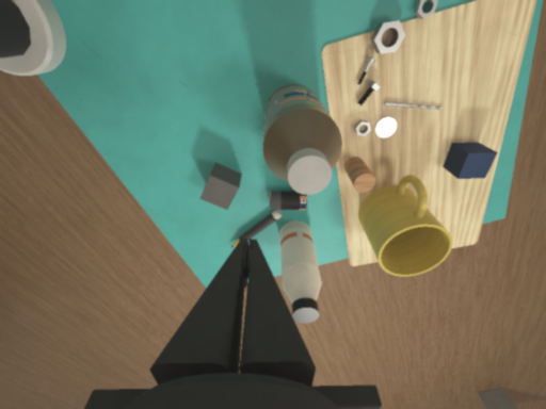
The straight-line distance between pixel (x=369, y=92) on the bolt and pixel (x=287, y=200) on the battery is 160mm.
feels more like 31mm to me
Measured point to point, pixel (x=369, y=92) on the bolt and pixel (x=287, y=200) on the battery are 160mm apart.
